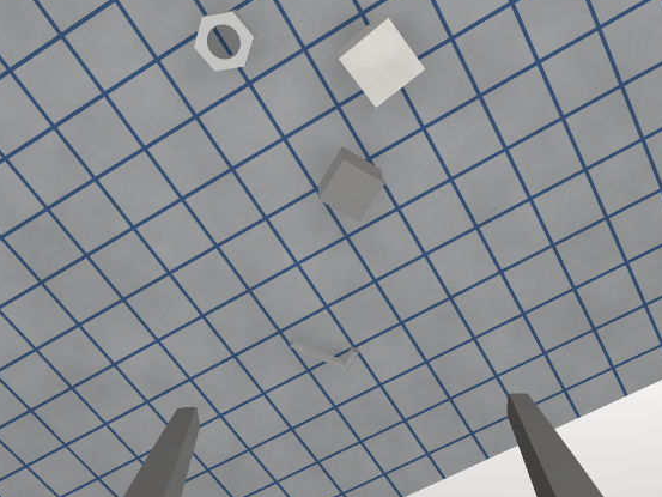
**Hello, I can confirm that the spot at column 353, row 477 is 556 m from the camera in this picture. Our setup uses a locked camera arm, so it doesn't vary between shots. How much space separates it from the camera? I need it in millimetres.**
556 m can't be right. It looks like about 556 mm.

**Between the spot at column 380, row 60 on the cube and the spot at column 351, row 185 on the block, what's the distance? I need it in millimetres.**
The distance is about 80 mm.

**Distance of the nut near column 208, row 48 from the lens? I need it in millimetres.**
Depth: 393 mm.

